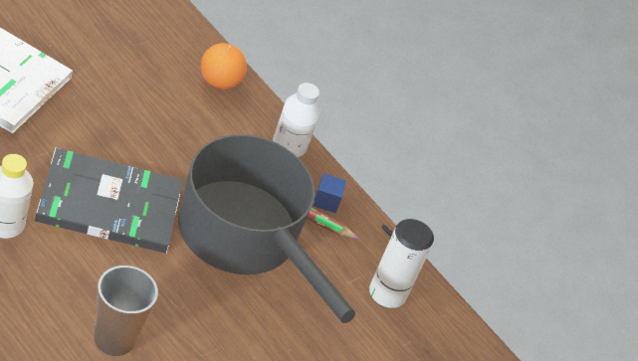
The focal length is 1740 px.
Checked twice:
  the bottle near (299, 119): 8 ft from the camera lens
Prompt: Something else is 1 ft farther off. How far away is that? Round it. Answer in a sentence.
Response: It works out to 9 ft.

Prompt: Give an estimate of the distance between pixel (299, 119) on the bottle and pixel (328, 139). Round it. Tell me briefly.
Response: Straight line: 4 ft.

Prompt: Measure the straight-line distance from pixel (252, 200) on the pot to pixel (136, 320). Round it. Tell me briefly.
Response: 1 ft

